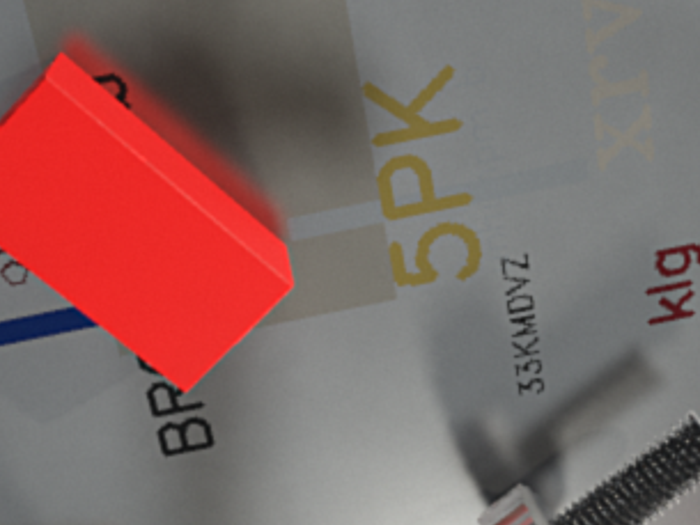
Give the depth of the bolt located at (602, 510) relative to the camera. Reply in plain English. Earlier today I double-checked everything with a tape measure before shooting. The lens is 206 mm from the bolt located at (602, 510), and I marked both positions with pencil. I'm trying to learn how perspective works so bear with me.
In camera coordinates, the bolt located at (602, 510) has a depth of 206 mm.
